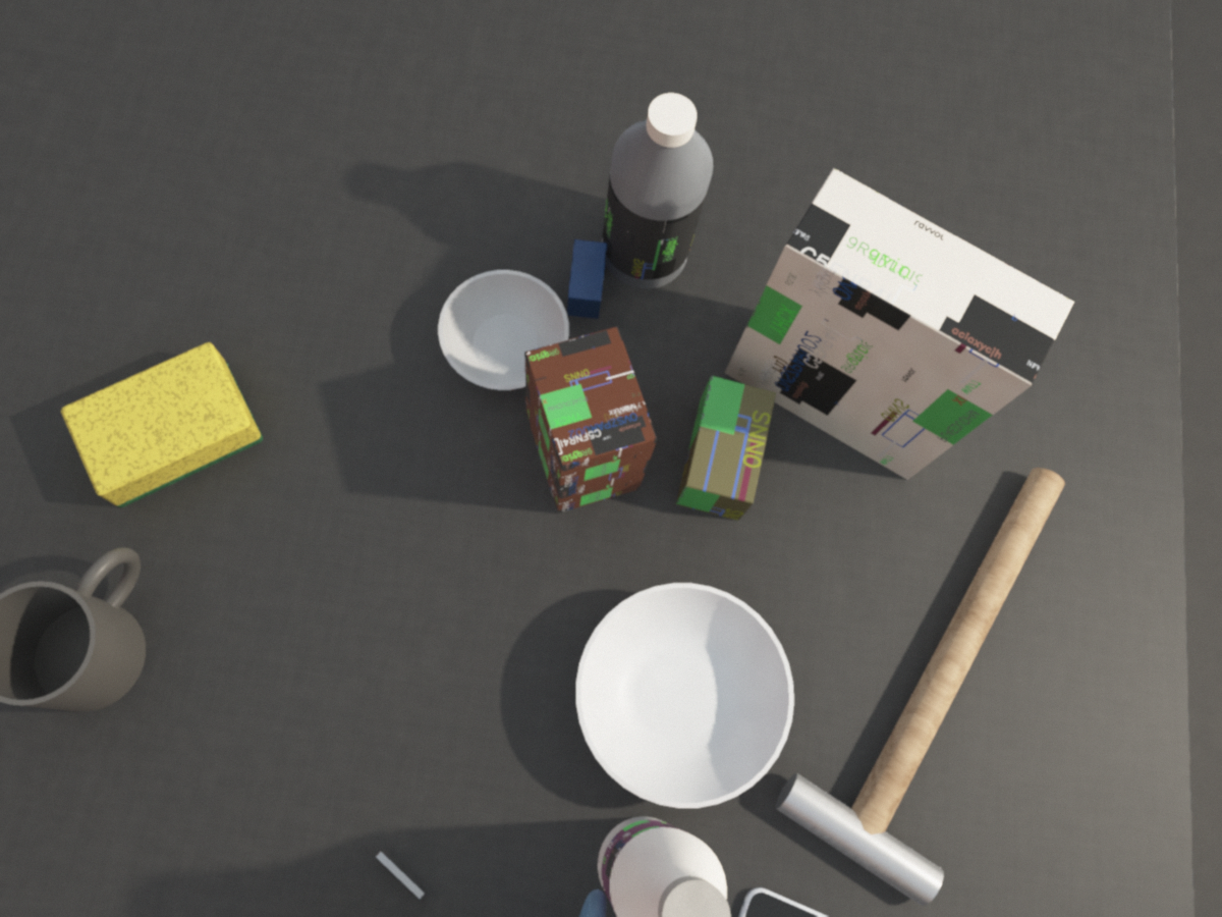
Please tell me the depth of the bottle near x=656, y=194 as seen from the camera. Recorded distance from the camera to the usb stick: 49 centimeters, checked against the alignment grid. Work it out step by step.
Physical span: about 6.5 cm
Opposite edges: (608, 184), (705, 197)
Span in the image = sqrt((705 - 608)^2 + (197 - 184)^2) = 98 px
Focal length: about 1010 px
Distance = focal length * physical span / span in the image = 1010 * 6.5 / 98 = 67.0 cm
